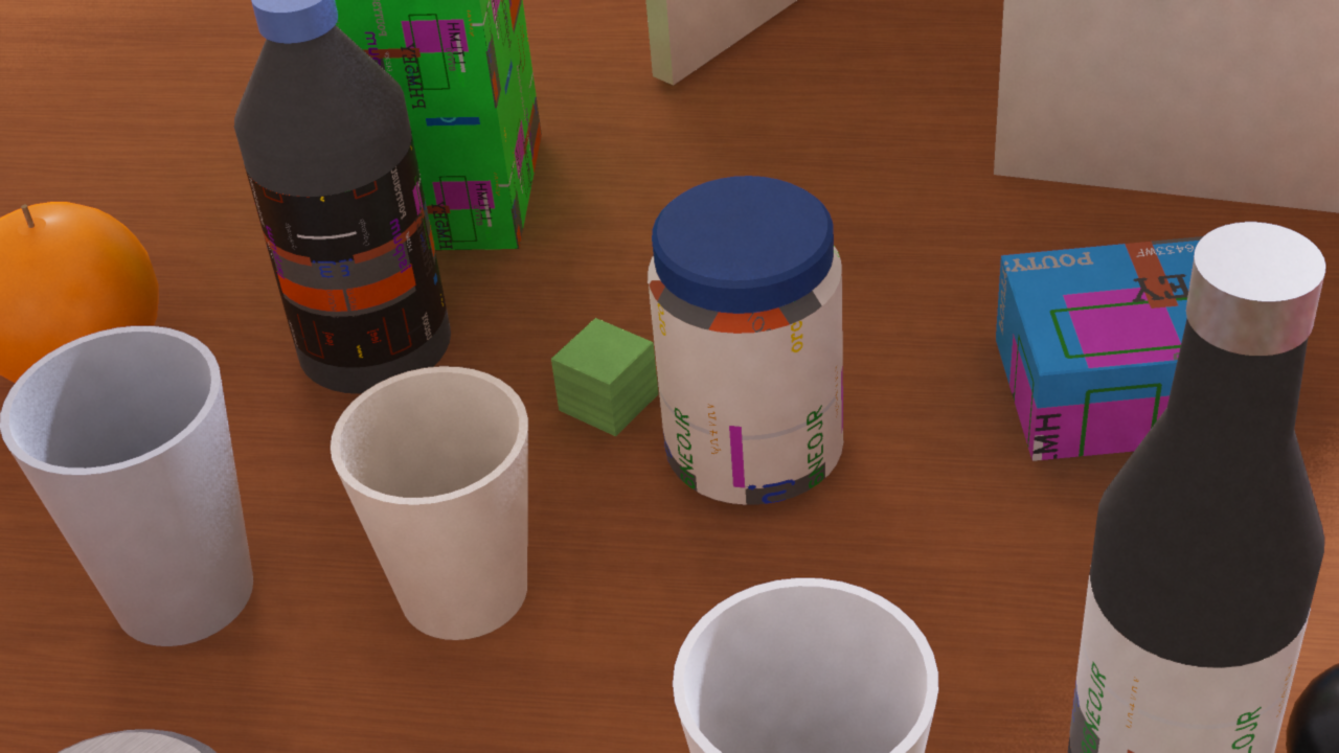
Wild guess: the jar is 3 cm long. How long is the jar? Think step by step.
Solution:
Distance from the camera ≈ 68.3 cm
Edge pixels: (743, 176), (747, 504)
Size in the image = √((747 − 743)² + (504 − 176)²) = 328 px
Focal length ≈ 1830 px
Actual size = distance from the camera × size in the image ÷ focal length = 68.3 × 328 ÷ 1830 = 12.2 cm
